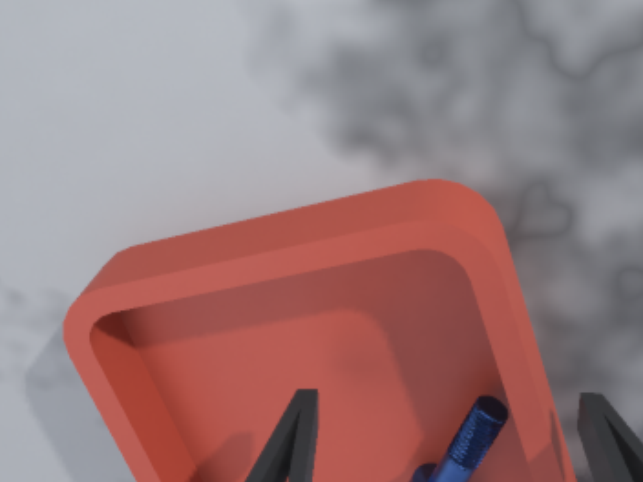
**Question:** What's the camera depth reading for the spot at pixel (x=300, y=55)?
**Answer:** Close to 13.1 centimetres.

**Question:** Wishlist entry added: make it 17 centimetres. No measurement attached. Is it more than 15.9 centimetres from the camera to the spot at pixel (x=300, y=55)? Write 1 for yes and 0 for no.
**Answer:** 0

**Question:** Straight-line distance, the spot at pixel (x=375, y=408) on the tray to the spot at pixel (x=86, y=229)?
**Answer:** Estimated: 5.9 centimetres.

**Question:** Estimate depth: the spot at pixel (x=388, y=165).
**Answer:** 13.7 centimetres.

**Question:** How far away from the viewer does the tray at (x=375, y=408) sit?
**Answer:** Around 15.6 centimetres.

